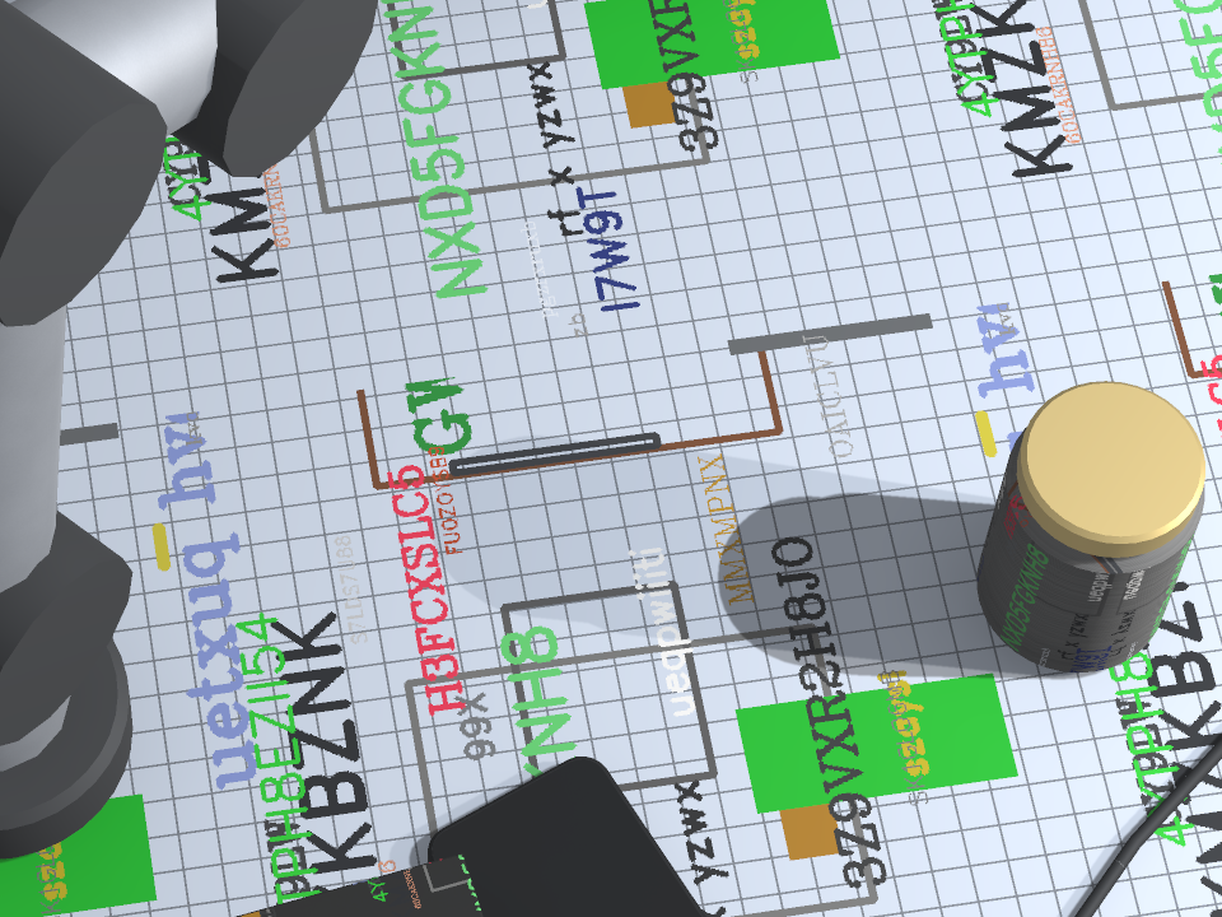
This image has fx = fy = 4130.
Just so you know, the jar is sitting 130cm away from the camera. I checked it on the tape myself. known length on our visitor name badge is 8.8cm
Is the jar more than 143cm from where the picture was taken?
no
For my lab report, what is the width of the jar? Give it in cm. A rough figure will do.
~6cm
